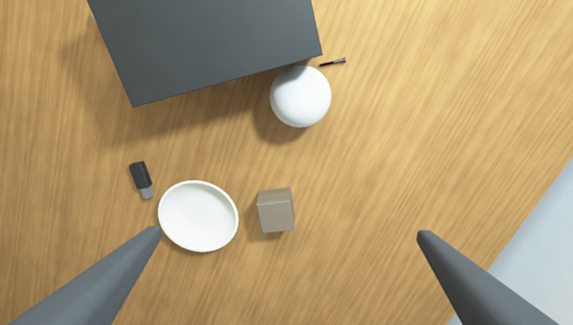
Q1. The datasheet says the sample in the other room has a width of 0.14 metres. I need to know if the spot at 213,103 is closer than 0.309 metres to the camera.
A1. No

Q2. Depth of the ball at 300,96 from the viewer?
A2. The camera is 0.318 metres from the ball at 300,96.

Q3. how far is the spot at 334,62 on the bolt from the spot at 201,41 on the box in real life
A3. roughly 0.157 metres

